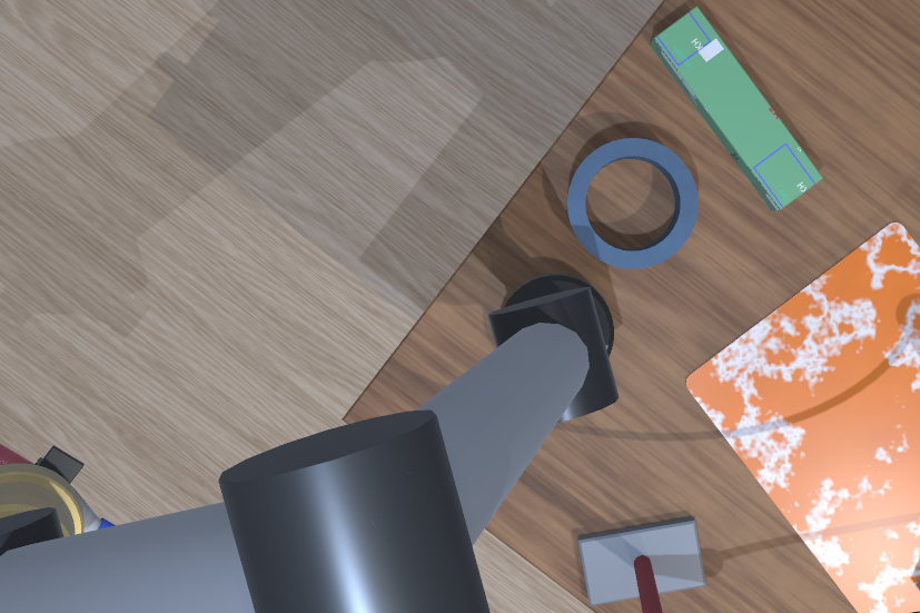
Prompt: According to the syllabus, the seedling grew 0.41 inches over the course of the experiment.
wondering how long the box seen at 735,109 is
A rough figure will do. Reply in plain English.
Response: Around 7 inches, longest side.

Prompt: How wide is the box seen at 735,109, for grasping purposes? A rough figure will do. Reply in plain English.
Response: About 2 inches across.

